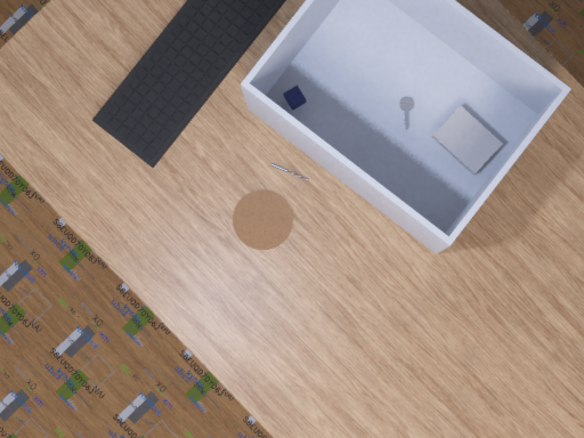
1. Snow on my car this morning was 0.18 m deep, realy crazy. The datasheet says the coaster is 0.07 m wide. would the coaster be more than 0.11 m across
no
